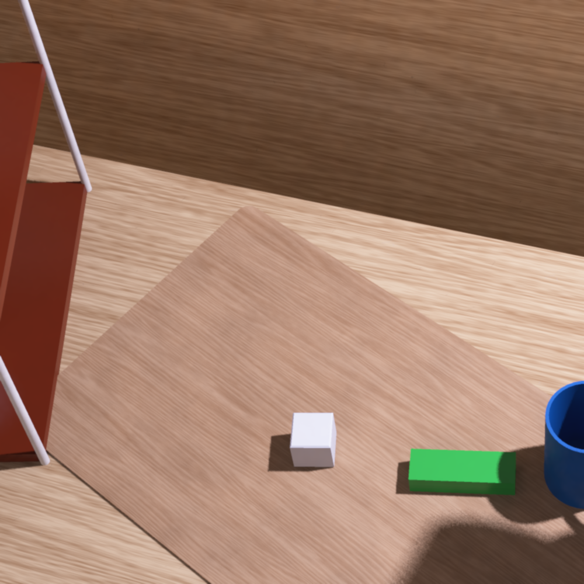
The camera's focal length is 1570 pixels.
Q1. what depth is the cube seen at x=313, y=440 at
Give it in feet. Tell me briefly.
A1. I'd say 4.7 feet.

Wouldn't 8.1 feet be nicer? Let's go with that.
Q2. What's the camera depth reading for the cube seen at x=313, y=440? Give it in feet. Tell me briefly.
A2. 4.7 feet from the camera.

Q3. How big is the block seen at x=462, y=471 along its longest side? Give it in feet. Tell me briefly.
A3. About 0.3 feet.

